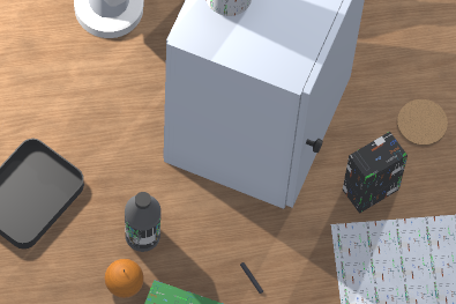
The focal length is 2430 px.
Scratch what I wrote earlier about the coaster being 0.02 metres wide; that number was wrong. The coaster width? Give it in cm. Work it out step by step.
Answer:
Distance ≈ 477.4 cm
Endpoints: (397, 122), (447, 122)
Size in pixels = 447 − 397 = 50 px
Physical size = distance × size in pixels / focal length = 477.4 × 50 / 2430 = 9.8 cm
